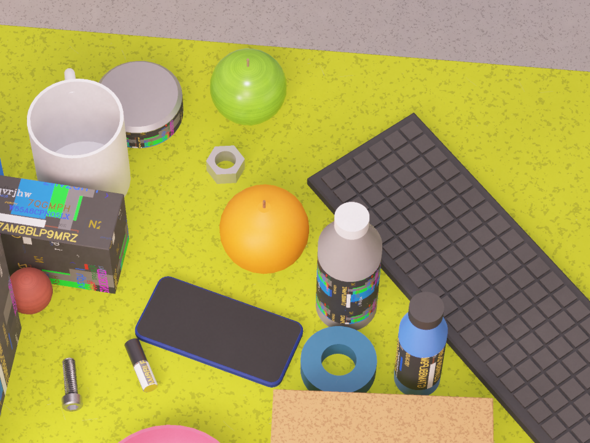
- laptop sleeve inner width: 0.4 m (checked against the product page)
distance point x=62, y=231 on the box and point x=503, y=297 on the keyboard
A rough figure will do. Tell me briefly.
Roughly 0.4 m in a straight line.
